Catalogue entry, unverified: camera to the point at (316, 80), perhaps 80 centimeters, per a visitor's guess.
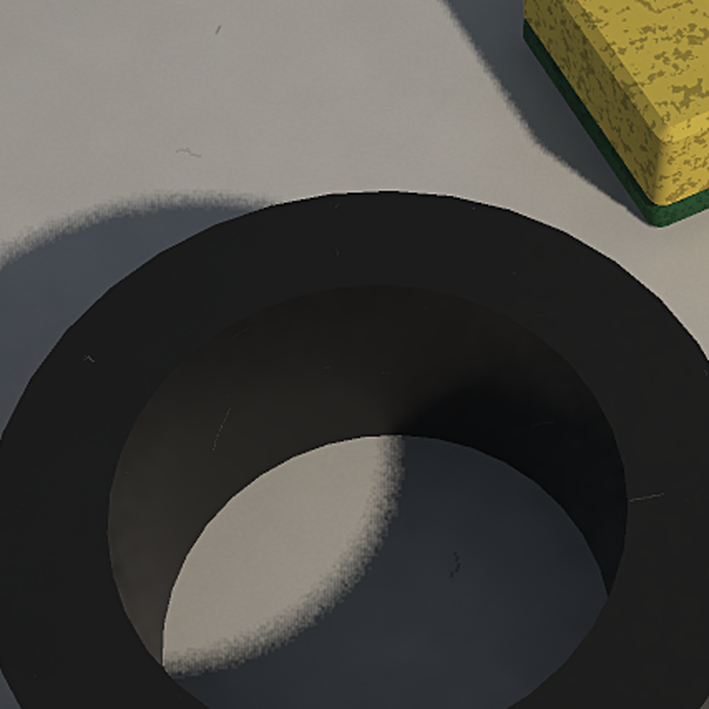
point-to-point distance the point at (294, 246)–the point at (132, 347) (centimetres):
3.1
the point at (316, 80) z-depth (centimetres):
36.8
